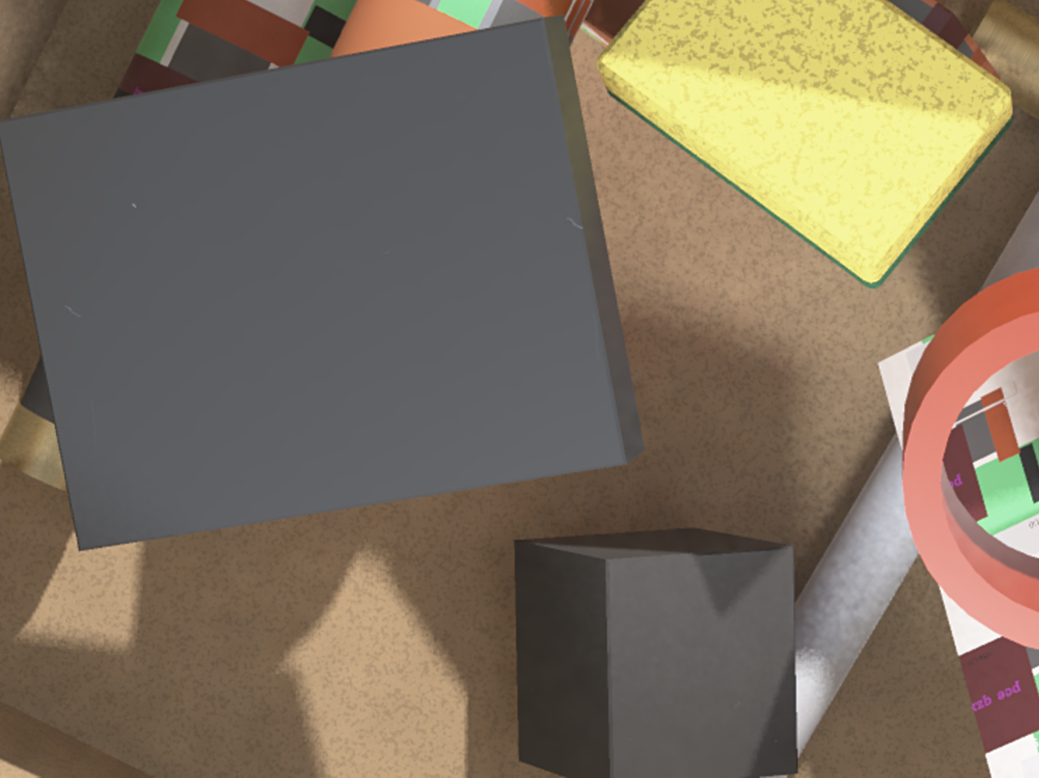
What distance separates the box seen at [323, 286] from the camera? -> about 93 centimeters
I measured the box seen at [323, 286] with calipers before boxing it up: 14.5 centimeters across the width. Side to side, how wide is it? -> 14.5 centimeters
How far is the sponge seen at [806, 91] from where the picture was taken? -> about 87.7 centimeters
